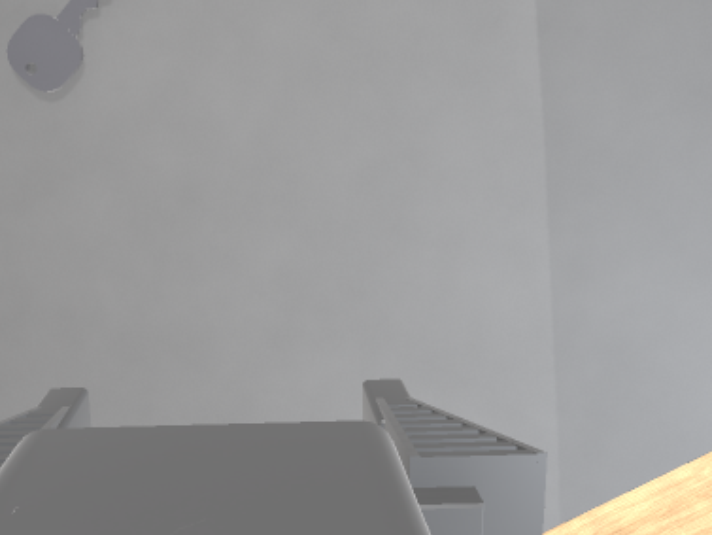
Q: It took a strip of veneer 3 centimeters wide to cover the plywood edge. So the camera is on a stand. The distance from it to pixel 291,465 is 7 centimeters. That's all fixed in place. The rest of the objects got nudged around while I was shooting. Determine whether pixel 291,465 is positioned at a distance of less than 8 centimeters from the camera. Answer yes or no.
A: yes
